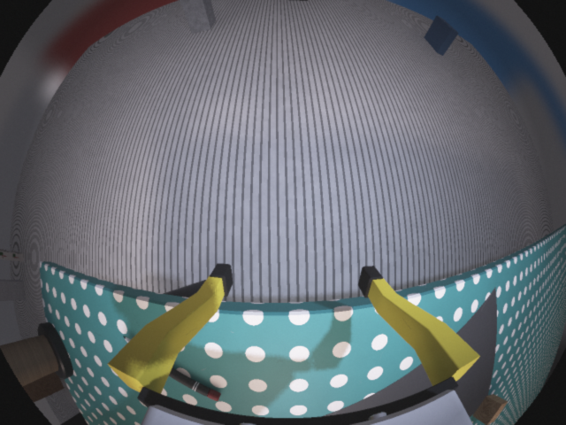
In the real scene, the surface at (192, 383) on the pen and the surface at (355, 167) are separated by 990 mm, point to point.
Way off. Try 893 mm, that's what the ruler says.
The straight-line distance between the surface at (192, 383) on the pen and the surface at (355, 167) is 893 mm.
